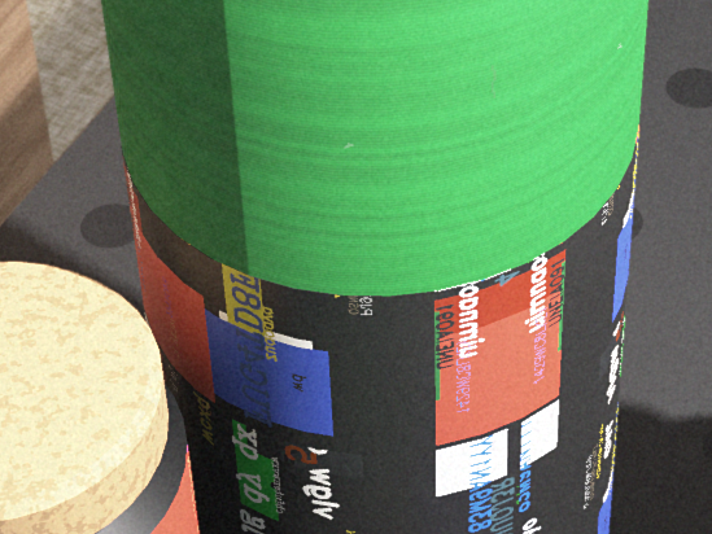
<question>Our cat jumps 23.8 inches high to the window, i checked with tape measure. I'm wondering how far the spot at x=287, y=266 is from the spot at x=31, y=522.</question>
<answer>~2.2 inches</answer>
